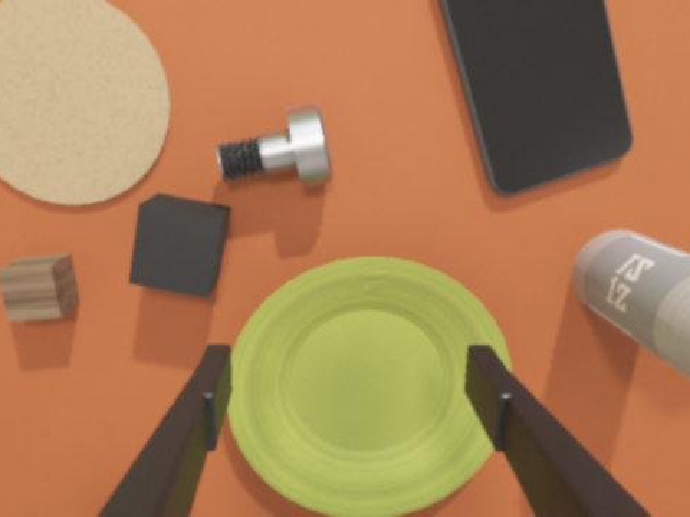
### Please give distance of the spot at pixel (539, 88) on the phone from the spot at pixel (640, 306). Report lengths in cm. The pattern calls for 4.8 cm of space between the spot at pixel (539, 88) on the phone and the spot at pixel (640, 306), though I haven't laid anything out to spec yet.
~11.3 cm

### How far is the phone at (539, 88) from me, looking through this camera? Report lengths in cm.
~29.7 cm

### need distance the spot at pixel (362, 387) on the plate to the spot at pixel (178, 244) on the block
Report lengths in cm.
~13.2 cm

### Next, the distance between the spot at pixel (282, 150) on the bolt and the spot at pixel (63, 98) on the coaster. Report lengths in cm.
~11.2 cm

